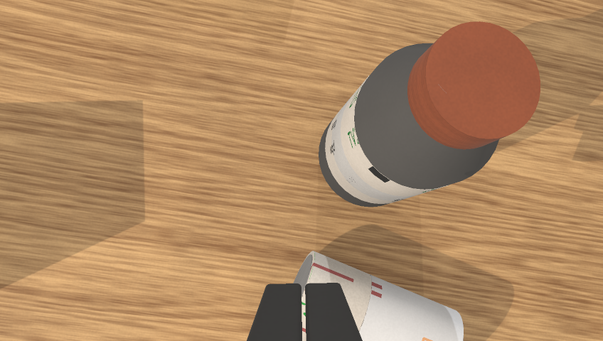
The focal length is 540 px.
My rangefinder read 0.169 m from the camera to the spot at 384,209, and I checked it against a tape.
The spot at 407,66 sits 0.109 m from the camera.
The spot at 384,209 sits 0.169 m from the camera.
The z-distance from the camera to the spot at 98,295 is 0.153 m.
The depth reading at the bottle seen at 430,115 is 0.098 m.
